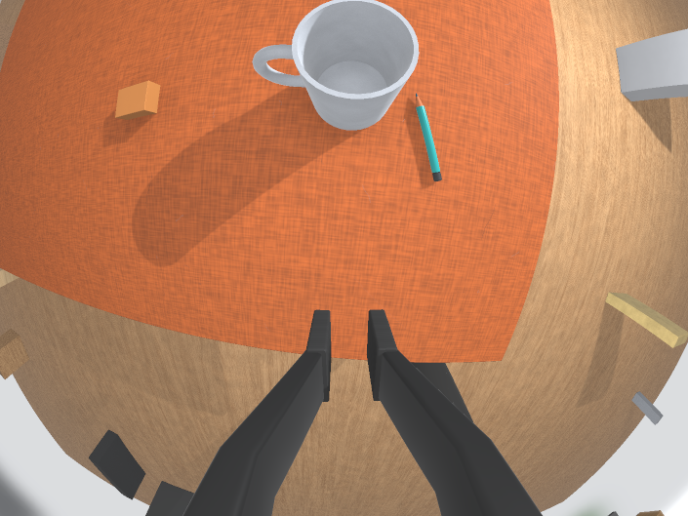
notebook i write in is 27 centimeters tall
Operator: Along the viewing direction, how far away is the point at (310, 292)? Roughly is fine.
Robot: 27 centimeters
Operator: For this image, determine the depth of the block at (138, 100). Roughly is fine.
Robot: 19 centimeters
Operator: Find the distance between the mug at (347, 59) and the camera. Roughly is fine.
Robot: 20 centimeters
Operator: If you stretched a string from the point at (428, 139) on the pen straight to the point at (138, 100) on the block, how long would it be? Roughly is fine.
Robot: 29 centimeters
